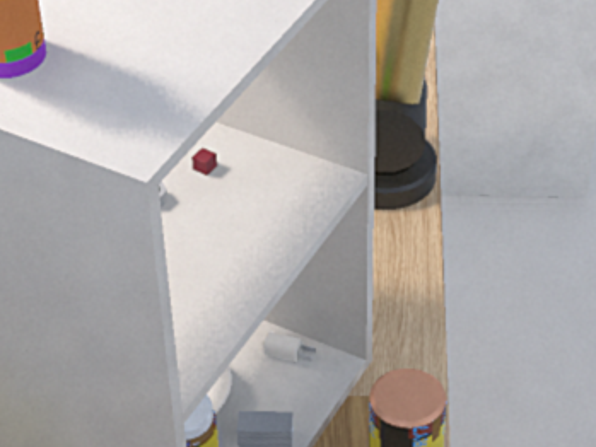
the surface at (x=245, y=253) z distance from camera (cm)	145
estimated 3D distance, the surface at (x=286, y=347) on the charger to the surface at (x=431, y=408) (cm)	22
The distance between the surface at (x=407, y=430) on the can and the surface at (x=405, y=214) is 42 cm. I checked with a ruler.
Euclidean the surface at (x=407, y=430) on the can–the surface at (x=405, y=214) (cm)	42
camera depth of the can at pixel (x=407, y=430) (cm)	151
